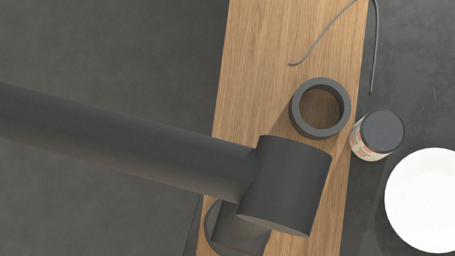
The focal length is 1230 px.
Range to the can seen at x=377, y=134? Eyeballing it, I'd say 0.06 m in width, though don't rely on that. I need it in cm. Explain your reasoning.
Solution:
True size ≈ 7.2 cm
Opposite edges: (365, 115), (388, 154)
Apparent size = √((388 − 365)² + (154 − 115)²) = 45 px
Distance = focal length × true size / apparent size = 1230 × 7.2 / 45 = 196.8 cm
